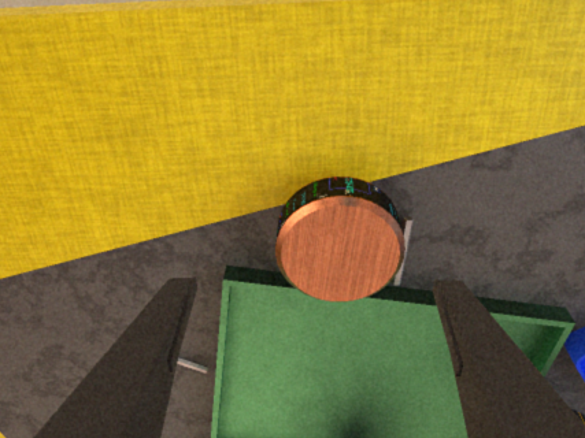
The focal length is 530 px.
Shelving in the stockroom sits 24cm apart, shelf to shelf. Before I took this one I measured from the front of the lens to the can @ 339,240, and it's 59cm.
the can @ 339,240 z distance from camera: 59cm
